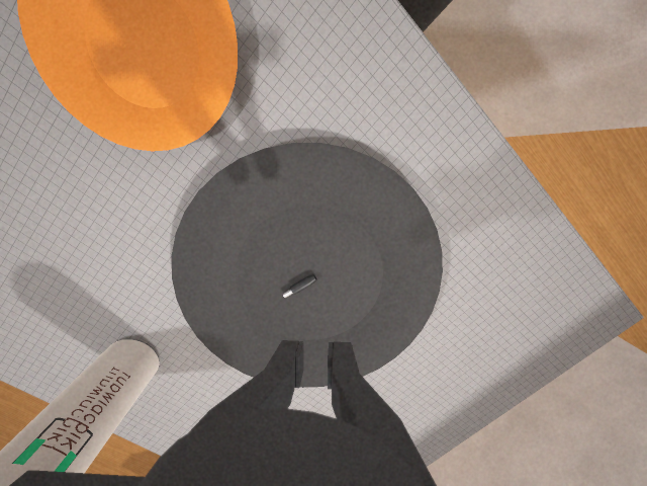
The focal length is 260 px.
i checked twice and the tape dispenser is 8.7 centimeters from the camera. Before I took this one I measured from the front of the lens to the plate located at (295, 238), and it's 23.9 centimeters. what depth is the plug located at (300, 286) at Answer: 24.5 centimeters
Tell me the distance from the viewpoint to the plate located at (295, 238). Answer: 23.9 centimeters
